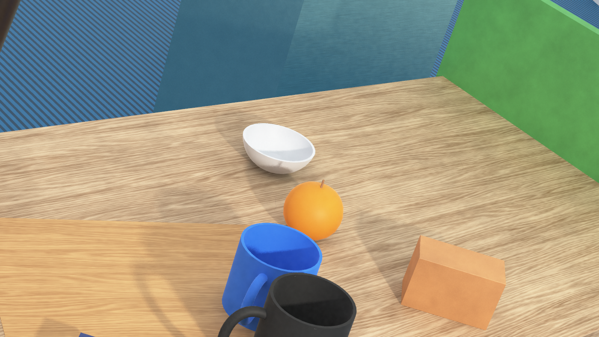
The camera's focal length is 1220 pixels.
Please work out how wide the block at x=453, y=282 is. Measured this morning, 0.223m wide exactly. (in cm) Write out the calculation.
Actual span: about 22.3 cm (from the question)
There's nothing to calculate: the width is 22.3 cm.
